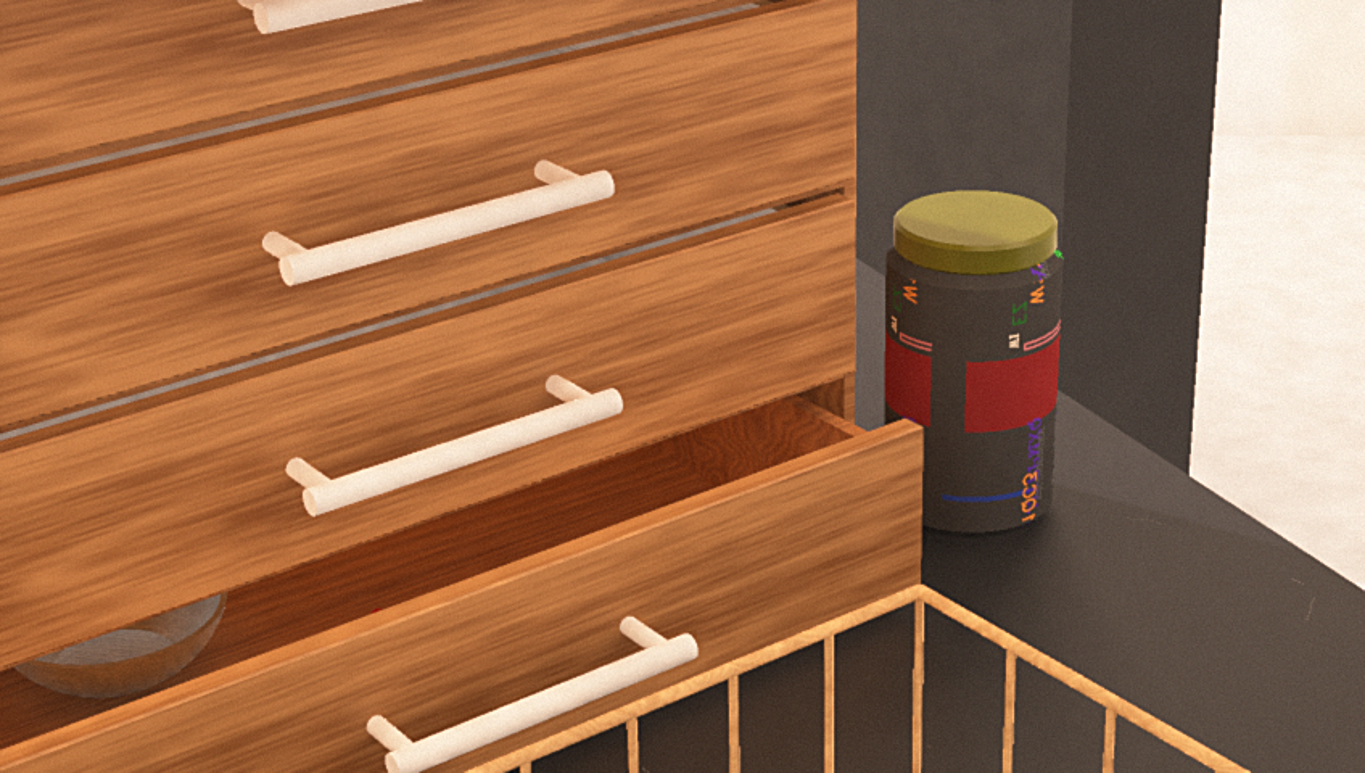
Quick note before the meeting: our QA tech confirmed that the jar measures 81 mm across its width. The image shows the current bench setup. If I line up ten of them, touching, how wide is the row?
810 mm
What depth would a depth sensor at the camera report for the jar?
1126 mm
